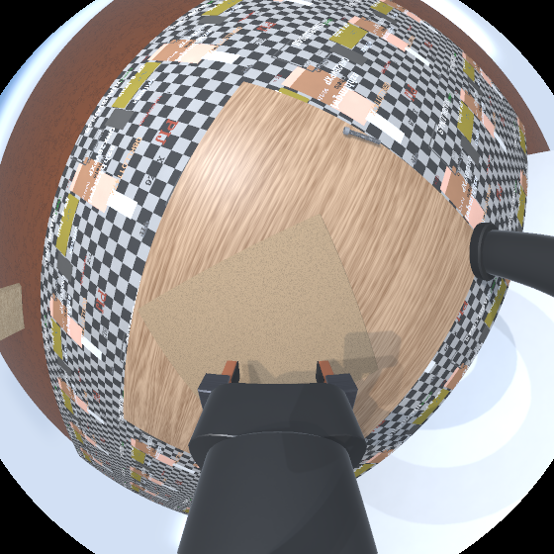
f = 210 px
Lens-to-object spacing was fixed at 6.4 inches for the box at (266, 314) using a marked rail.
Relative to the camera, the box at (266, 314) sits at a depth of 6.4 inches.
